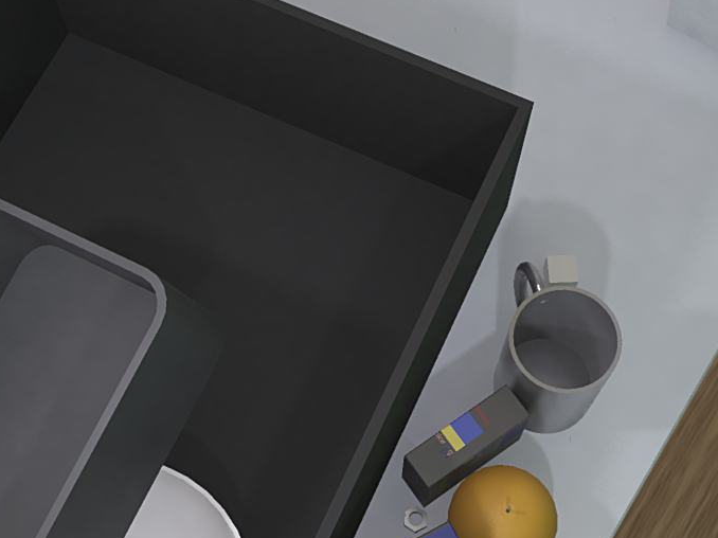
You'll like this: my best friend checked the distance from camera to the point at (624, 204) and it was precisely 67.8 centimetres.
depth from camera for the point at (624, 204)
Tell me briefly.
According to the information above, 67.8 centimetres.

